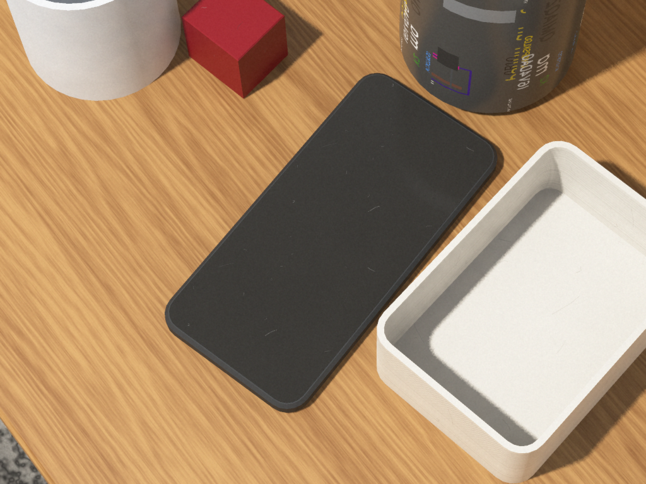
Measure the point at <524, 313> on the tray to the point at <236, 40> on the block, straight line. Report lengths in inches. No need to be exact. approximately 7 inches
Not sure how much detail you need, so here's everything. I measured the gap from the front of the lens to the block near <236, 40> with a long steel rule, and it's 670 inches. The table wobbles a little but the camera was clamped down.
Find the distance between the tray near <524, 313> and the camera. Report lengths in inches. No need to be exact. approximately 28 inches
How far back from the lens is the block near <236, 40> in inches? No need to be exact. It looks closer to 29 inches, so I'd double-check that 670 inches.
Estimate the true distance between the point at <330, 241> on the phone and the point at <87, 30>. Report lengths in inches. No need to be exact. approximately 5 inches
